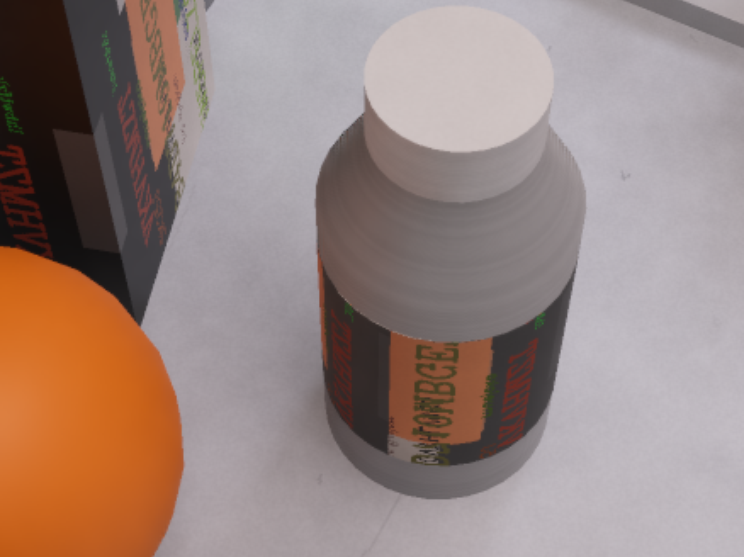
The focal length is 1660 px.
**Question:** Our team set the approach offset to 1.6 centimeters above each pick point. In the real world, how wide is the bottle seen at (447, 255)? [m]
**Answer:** About 0.045 m.

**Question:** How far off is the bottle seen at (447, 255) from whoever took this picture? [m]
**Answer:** About 0.272 m.

